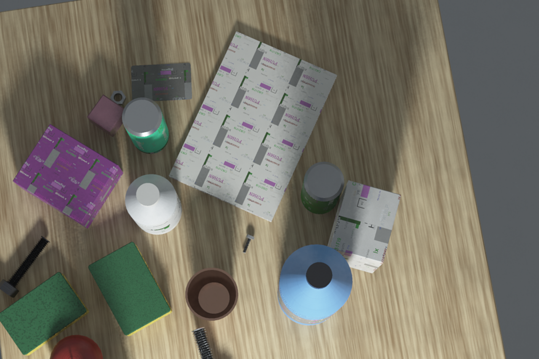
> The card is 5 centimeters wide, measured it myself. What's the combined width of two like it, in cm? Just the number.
10
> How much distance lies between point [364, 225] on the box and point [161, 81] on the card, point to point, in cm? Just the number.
37
